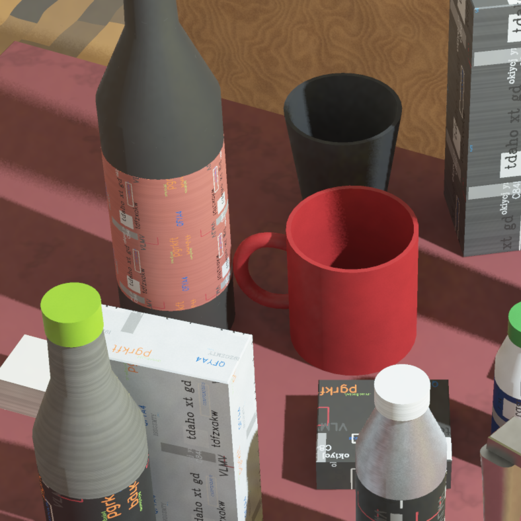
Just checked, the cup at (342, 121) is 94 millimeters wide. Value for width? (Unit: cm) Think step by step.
Physical size = 9.4 cm (as stated)
So the width is 9.4 cm.
